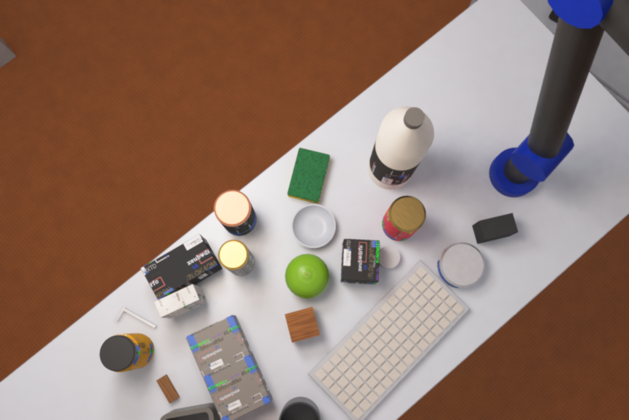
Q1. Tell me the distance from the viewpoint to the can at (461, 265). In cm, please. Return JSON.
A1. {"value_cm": 120.7}

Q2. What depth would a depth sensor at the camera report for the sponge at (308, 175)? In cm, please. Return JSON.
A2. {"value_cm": 124.8}

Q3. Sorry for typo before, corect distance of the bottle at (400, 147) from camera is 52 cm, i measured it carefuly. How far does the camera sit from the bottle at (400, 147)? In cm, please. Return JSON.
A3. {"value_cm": 52}

